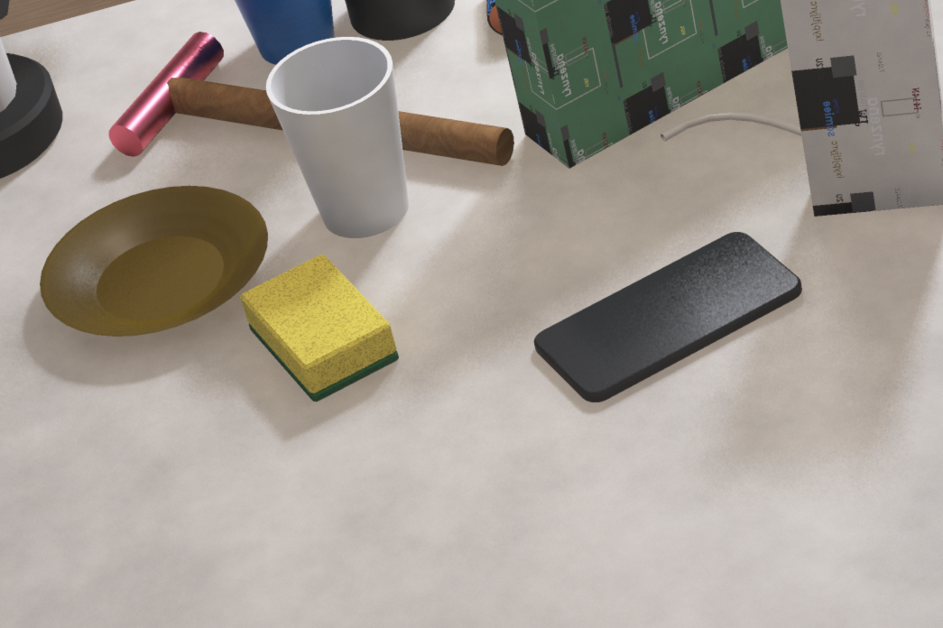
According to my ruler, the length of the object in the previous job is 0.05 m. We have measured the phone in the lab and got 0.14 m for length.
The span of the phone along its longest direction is 0.14 m.
